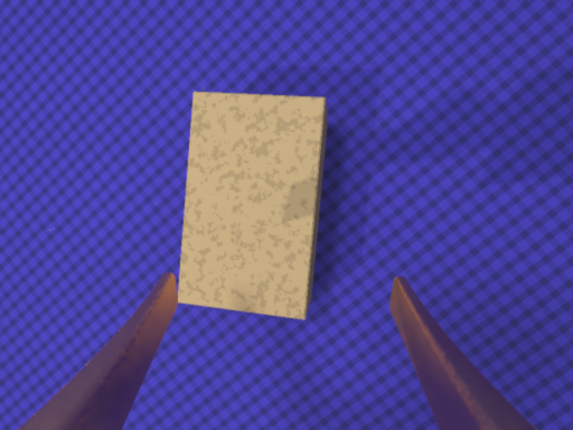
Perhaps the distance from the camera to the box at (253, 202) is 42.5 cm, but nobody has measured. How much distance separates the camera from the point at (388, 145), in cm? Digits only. 20.9
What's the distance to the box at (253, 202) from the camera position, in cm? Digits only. 17.3
